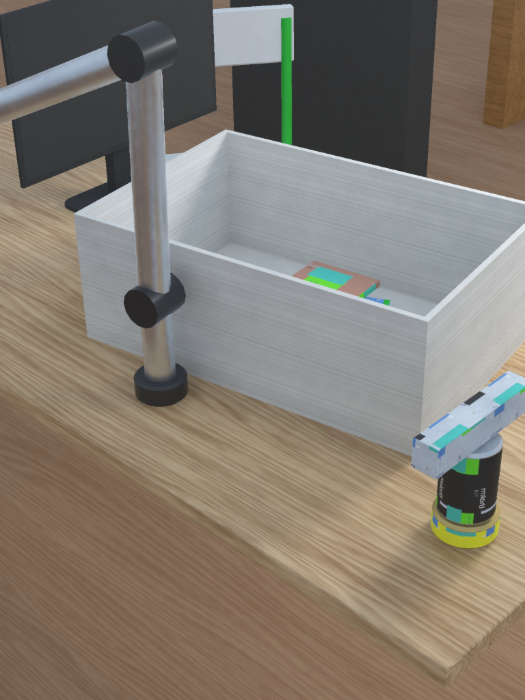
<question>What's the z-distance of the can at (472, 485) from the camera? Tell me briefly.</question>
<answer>Roughly 1.42 m.</answer>
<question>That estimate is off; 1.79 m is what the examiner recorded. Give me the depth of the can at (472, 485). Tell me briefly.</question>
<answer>1.79 m.</answer>
